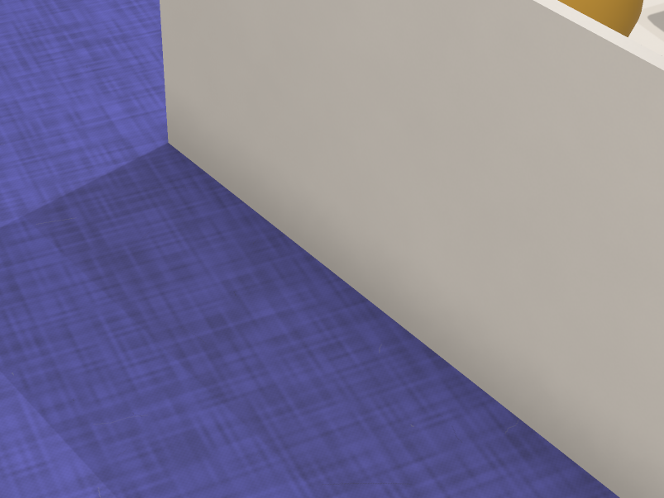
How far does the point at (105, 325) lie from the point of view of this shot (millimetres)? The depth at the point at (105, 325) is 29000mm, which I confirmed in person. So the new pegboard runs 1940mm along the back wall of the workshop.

About 565mm, going by the photo. Is 29000mm a typo?

